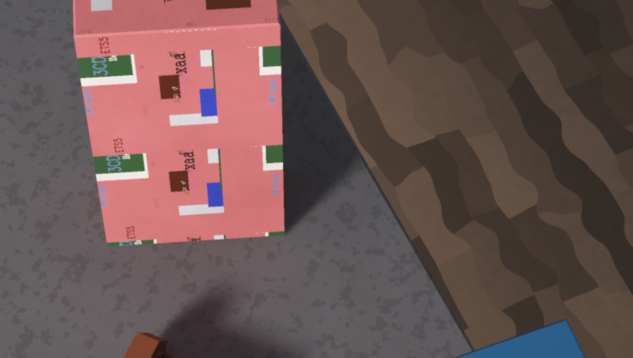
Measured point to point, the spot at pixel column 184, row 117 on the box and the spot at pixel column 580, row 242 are 999 mm apart.
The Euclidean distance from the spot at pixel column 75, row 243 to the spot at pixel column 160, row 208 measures 55 mm.
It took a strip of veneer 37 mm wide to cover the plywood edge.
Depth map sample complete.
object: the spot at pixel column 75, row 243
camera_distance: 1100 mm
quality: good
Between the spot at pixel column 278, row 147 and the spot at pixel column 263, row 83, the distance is 55 mm.
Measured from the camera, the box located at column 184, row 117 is 1002 mm away.
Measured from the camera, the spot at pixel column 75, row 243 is 1100 mm away.
